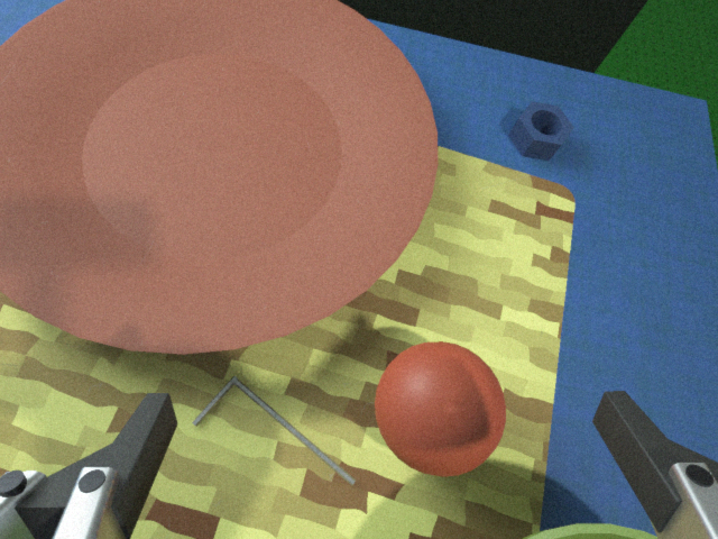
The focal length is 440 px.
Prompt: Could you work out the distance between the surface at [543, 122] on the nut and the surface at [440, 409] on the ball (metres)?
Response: Close to 0.221 m.

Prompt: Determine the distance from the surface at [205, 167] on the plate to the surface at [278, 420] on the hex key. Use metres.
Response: 0.15 m

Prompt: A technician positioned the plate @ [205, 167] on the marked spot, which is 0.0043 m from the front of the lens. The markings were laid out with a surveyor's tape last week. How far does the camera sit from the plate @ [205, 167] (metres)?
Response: Roughly 0.259 m. The 0.0043 m figure must have the wrong number or unit.

